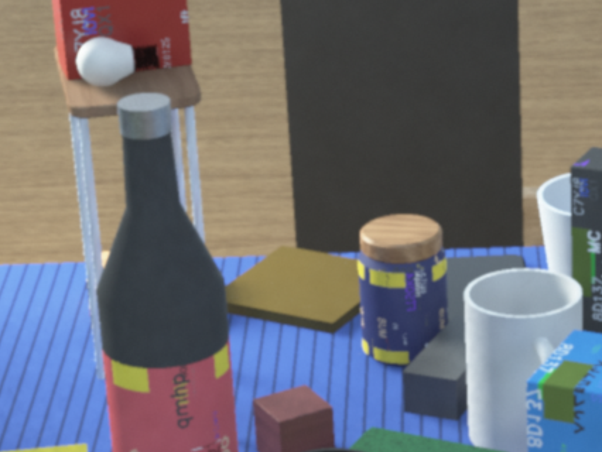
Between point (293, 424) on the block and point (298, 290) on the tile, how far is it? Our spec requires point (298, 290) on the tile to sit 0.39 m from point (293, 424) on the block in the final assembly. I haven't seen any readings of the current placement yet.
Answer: Straight line: 0.27 m.
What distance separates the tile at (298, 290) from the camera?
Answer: I'd say 1.87 m.
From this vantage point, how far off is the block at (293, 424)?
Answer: It's roughly 1.61 m from the lens.
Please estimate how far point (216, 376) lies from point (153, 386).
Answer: 0.04 m or so.
